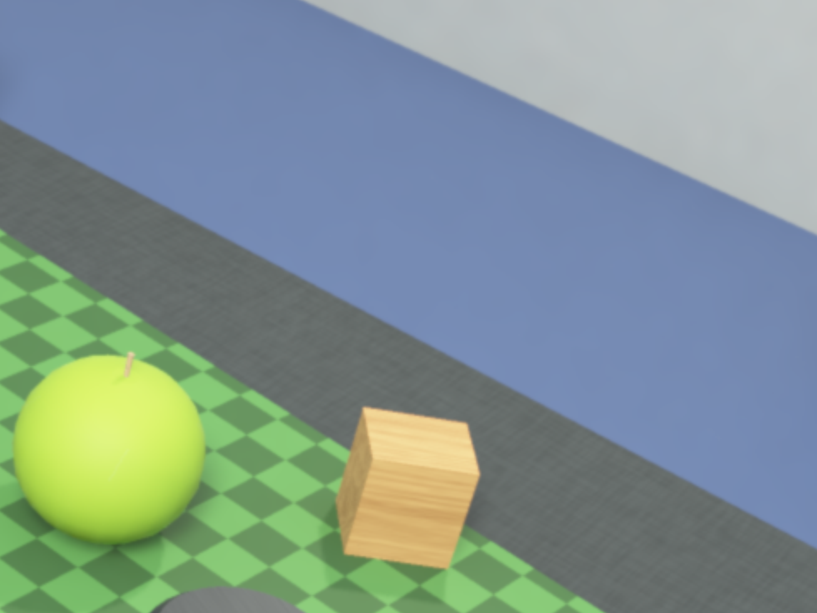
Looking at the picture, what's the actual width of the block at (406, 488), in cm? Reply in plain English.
The block at (406, 488) measures 5.6 centimetres across.
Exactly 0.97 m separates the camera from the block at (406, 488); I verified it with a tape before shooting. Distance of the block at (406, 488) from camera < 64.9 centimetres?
no
